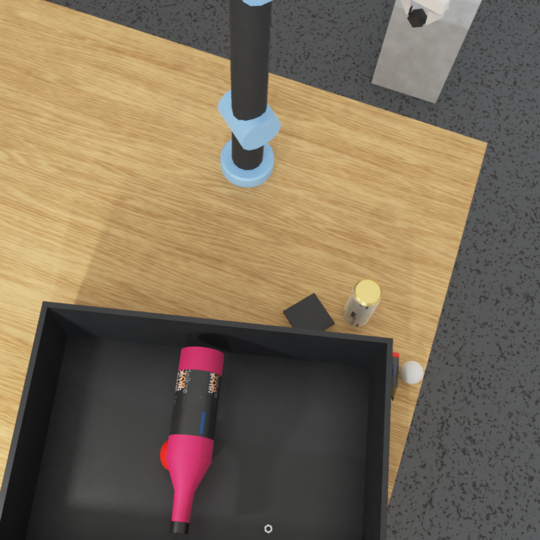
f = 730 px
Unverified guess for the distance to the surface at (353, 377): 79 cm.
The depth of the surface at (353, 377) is 139.6 cm.
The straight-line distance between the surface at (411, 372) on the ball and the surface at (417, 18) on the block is 67.2 cm.
